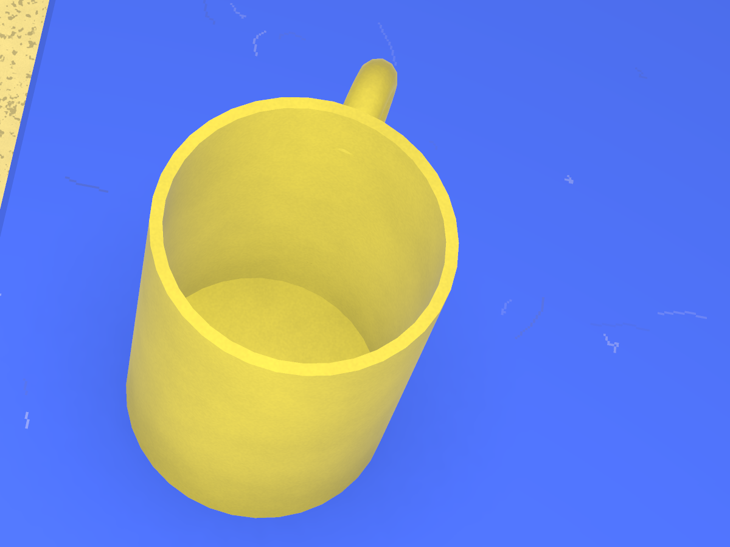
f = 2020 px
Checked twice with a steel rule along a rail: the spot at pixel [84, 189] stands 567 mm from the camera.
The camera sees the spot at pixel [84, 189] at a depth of 567 mm.
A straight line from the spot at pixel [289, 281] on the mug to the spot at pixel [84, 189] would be 64 mm long.
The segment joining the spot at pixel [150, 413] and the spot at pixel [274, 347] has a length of 52 mm.
